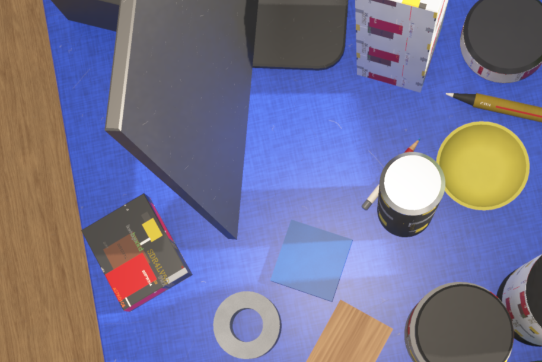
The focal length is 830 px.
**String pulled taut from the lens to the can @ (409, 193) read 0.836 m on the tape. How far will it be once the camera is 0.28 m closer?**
0.556 m.

